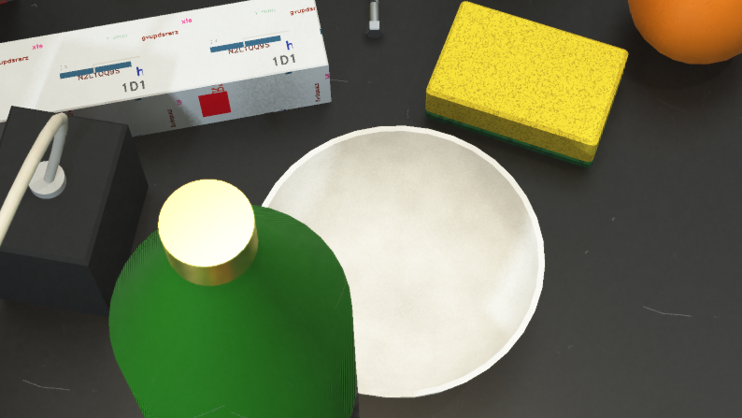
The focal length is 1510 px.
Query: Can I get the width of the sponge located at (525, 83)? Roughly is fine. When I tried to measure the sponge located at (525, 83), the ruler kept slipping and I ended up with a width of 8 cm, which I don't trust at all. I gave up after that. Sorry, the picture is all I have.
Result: 7 cm.
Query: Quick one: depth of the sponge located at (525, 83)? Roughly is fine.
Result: 82 cm.
